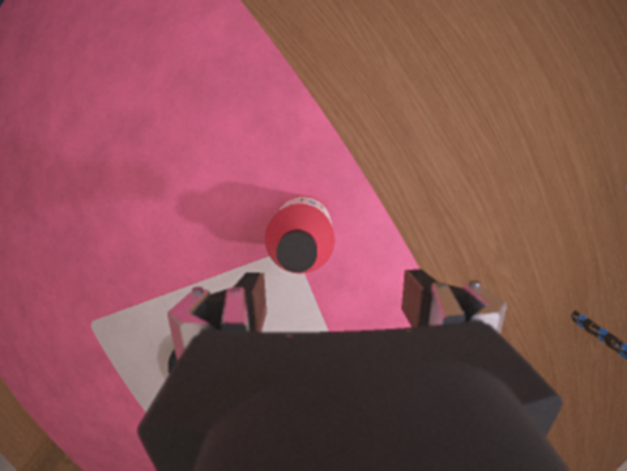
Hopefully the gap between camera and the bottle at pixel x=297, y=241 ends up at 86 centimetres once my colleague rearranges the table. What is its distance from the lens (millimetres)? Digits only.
223

